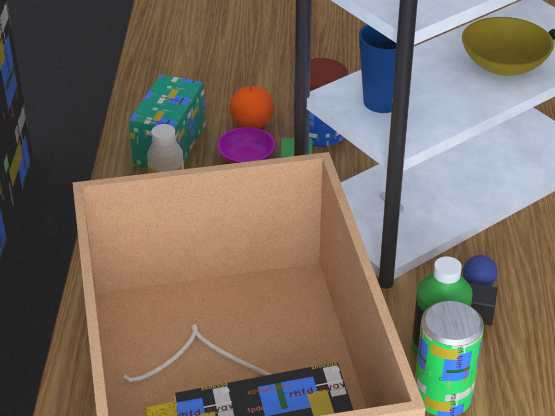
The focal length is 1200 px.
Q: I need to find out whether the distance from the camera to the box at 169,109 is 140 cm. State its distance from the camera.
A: 163 cm
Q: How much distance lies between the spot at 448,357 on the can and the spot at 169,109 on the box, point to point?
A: 58 cm
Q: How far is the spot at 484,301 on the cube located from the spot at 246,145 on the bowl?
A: 45 cm
